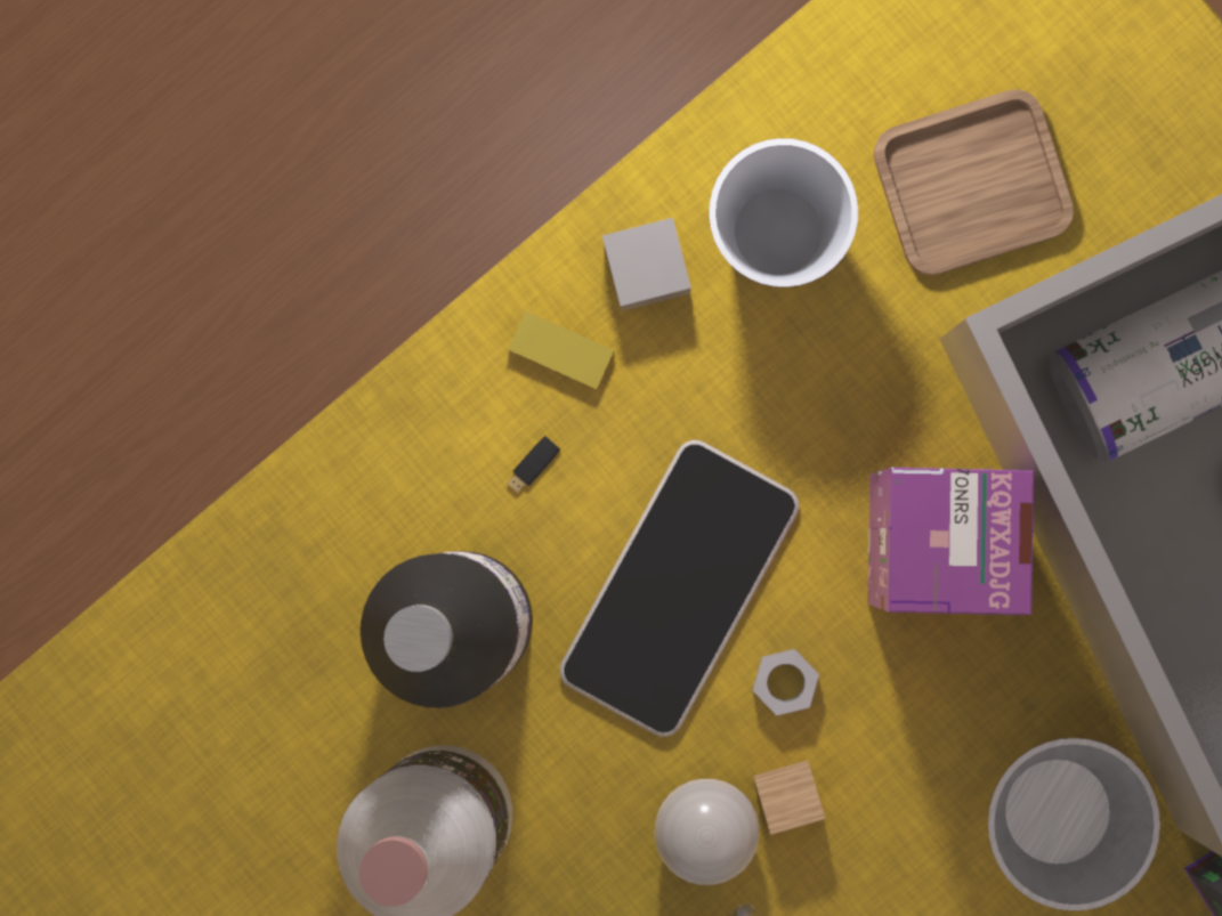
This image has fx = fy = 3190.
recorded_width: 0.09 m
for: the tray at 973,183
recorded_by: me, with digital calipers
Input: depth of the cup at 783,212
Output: 1.66 m from the camera.
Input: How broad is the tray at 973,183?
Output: Using the given value, 0.09 m.
